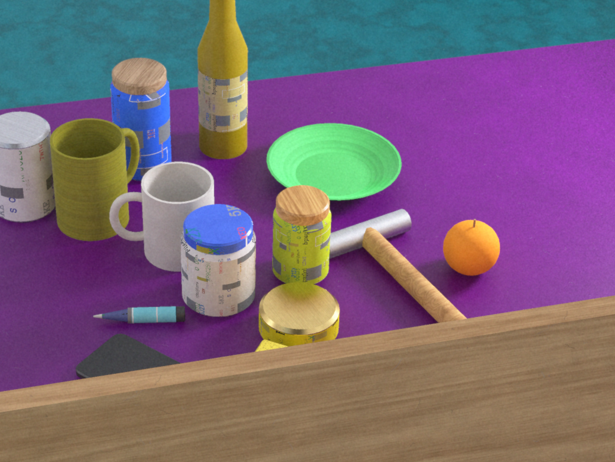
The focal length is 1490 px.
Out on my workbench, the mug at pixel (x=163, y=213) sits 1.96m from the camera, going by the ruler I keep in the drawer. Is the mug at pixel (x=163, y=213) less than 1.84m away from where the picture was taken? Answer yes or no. No.
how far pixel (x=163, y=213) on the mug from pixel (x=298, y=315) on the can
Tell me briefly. It comes to 0.23m.
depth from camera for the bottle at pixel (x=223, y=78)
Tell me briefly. 2.15m.
